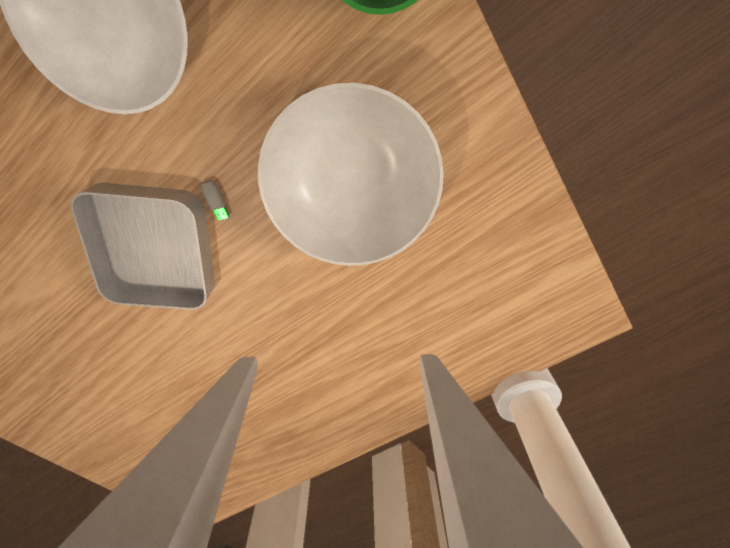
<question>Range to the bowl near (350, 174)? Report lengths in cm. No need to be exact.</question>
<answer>36 cm</answer>
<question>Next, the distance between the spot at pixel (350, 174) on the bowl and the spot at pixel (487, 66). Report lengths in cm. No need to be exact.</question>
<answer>15 cm</answer>
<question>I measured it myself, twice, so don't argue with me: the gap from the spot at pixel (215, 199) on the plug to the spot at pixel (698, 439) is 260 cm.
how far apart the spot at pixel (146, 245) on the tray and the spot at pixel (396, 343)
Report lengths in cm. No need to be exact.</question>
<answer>32 cm</answer>
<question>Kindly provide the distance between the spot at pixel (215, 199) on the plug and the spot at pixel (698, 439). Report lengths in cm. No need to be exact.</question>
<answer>260 cm</answer>
